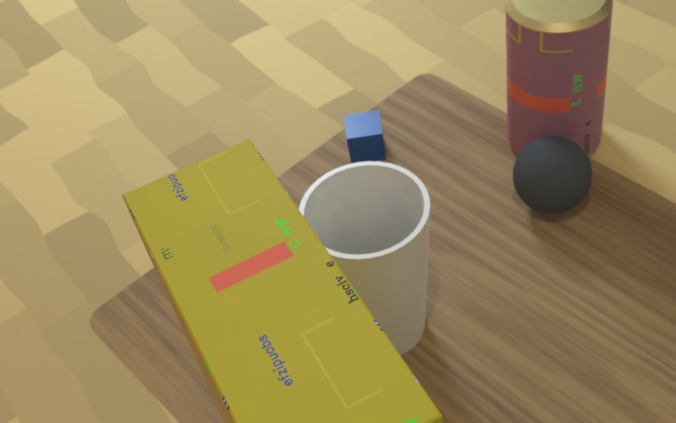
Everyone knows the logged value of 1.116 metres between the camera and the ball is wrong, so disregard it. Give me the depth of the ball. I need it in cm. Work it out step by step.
True span ~ 5.0 cm
Endpoints: (513, 174), (591, 174)
Apparent span = 591 - 513 = 78 px
Focal length ~ 920 px
Distance = focal length * true span / apparent span = 920 * 5.0 / 78 = 59.0 cm
